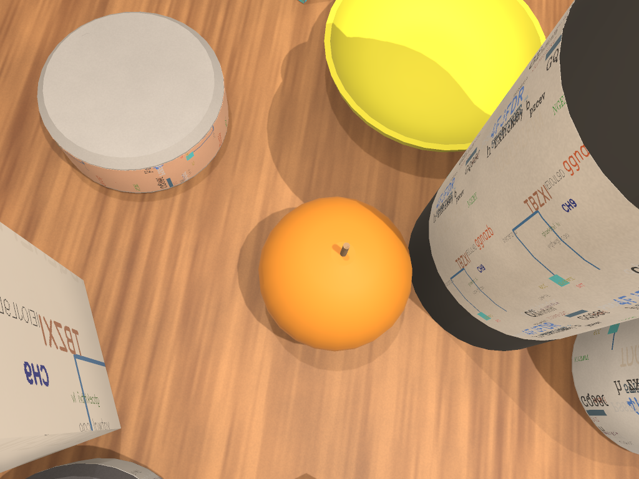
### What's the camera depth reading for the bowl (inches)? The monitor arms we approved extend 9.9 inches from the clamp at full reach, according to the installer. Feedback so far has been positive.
12

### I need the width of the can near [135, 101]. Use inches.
3.3

